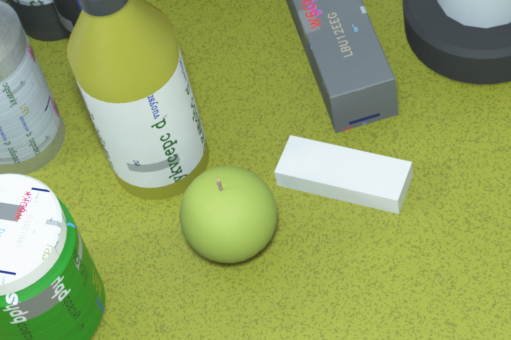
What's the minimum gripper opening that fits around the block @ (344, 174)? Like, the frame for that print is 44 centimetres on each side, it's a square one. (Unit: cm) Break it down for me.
Distance ~ 87.1 cm
Edges: (337, 199), (349, 148)
Span in pixels = sqrt((349 - 337)**2 + (199 - 148)**2) = 52 px
Focal length ~ 1350 px
Actual span = distance * span in pixels / focal length = 87.1 * 52 / 1350 = 3.4 cm
